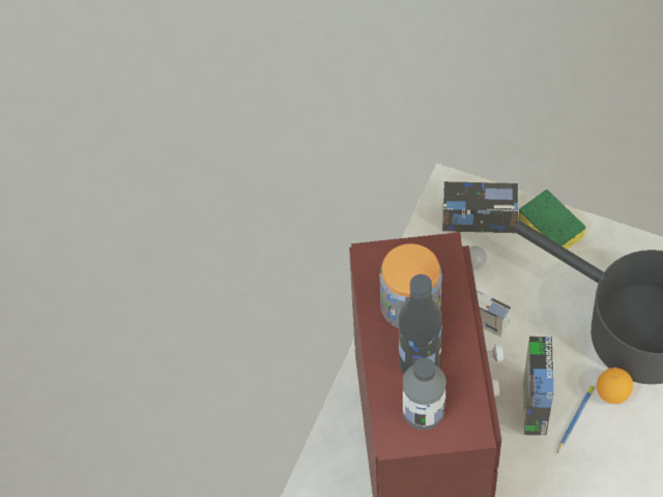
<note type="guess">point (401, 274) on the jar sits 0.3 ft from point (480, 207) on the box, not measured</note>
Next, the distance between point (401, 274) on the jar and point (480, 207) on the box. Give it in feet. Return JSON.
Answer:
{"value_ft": 1.9}
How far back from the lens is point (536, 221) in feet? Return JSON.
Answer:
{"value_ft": 9.7}
